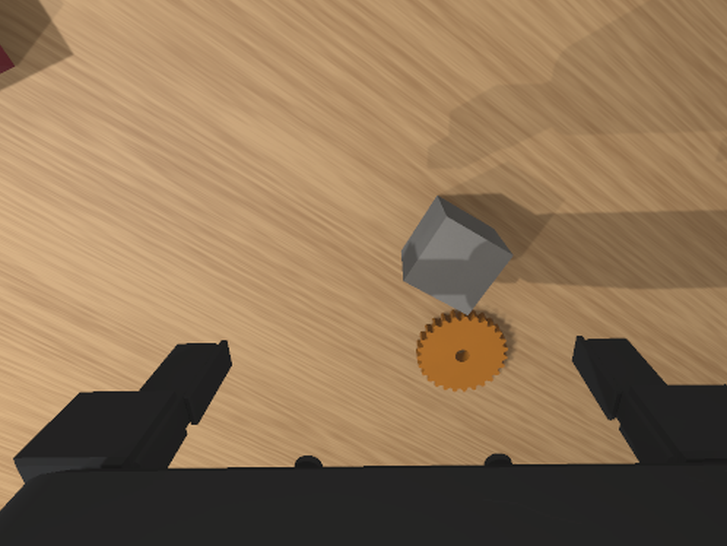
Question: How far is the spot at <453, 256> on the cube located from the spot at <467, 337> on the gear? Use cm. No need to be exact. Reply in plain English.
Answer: Close to 7 cm.

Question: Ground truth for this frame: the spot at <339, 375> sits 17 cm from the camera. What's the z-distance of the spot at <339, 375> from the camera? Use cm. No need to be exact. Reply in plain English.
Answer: Using the given value, 17 cm.

